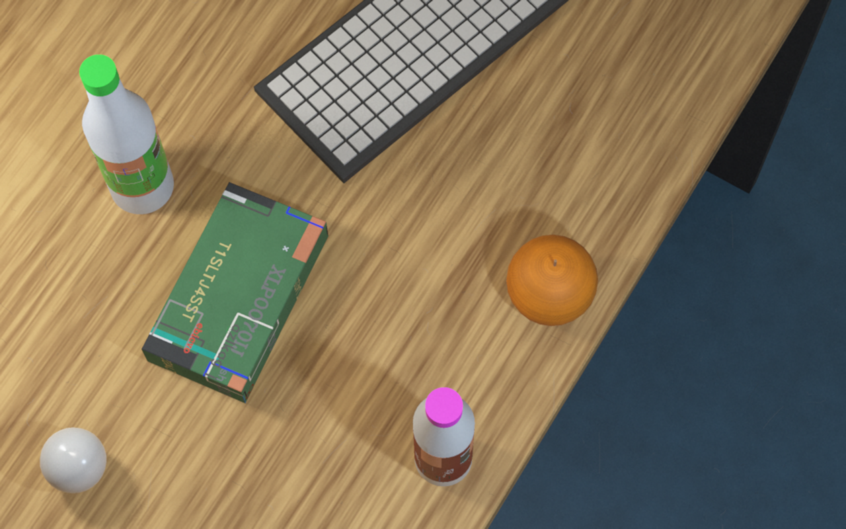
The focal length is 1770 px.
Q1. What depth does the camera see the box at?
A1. 158 cm

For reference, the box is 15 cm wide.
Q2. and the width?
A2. 15 cm

